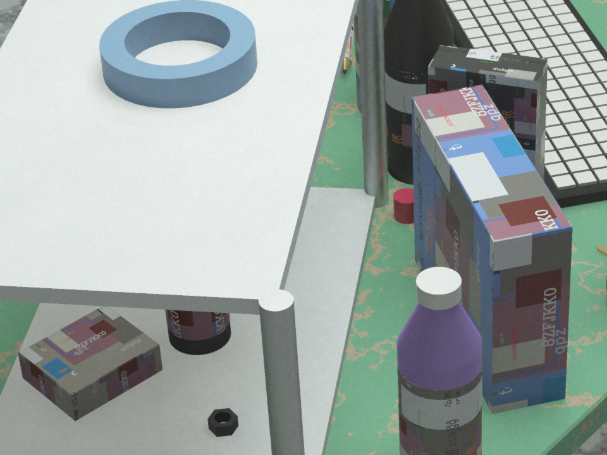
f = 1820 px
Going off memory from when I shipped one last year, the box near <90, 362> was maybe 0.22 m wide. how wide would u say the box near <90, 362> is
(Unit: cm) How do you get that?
Distance from the camera ≈ 138.5 cm
Opposite edges: (39, 391), (141, 331)
Apparent size = √((141 − 39)² + (391 − 331)²) = 118 px
Real size = distance from the camera × apparent size / focal length = 138.5 × 118 / 1820 = 9.0 cm
